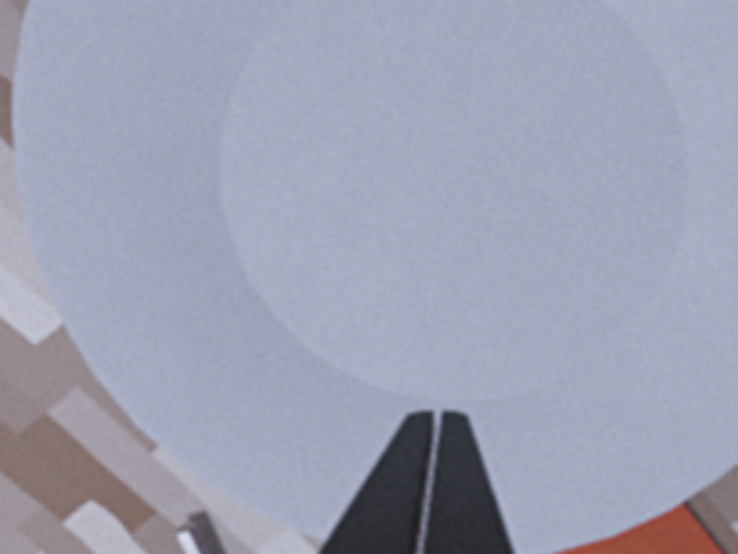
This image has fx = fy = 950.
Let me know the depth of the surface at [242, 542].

Approximately 311 mm.

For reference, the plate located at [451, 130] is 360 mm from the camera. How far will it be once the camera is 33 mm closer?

327 mm.

